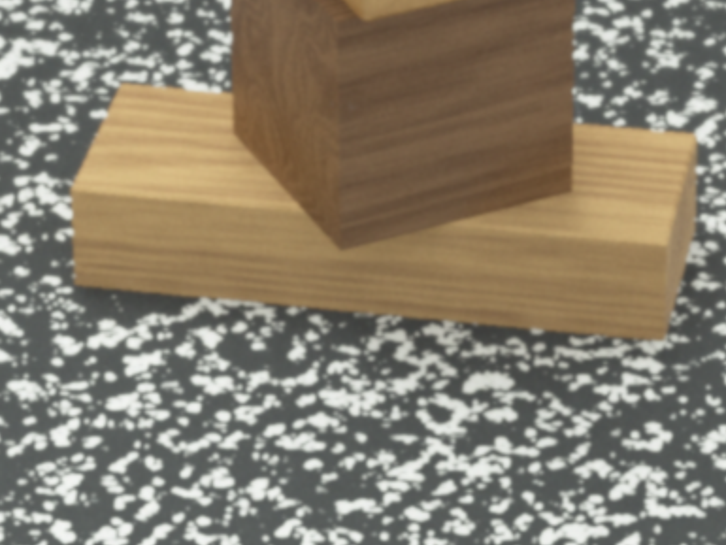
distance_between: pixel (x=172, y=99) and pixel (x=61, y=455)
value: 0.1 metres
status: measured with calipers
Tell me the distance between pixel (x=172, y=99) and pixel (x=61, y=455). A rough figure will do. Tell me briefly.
I get 0.1 metres.
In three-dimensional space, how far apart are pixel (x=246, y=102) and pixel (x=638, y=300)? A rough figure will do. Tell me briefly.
Straight line: 0.09 metres.
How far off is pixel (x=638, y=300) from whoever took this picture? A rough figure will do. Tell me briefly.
It's 1.02 metres away.
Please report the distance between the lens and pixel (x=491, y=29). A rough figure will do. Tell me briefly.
Depth: 1 metre.
